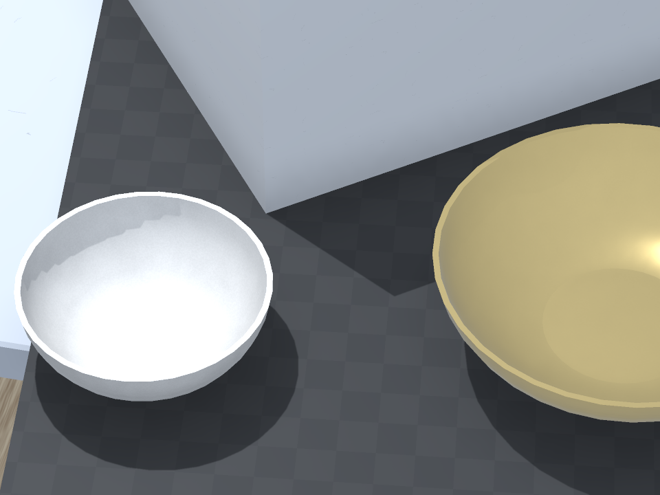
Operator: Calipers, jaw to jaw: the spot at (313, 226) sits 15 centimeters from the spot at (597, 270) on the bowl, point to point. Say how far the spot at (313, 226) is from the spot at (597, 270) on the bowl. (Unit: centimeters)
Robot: You said it's 15 centimeters.
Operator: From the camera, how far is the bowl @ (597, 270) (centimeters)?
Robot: The depth is 134 centimeters.
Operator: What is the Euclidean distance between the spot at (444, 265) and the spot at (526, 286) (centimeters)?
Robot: 6 centimeters
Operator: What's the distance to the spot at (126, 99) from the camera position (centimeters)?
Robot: That's 143 centimeters.
